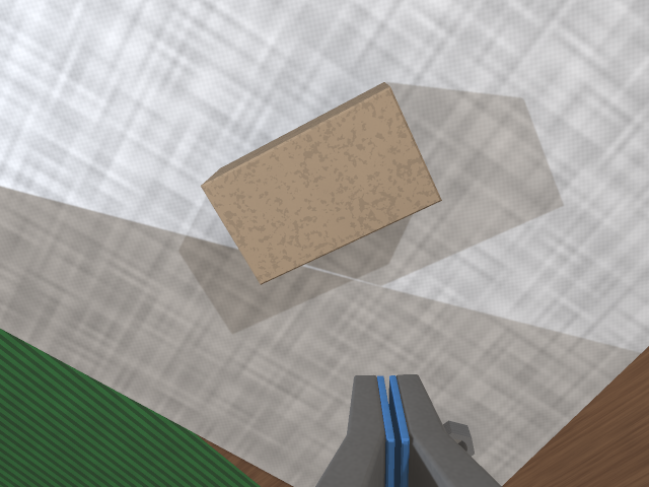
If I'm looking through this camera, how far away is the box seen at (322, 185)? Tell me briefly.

Relative to the camera, the box seen at (322, 185) sits at a depth of 20.5 cm.

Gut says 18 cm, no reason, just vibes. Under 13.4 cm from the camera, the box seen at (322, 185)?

no

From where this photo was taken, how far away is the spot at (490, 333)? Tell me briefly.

The distance from the camera to the spot at (490, 333) is 26.5 cm.

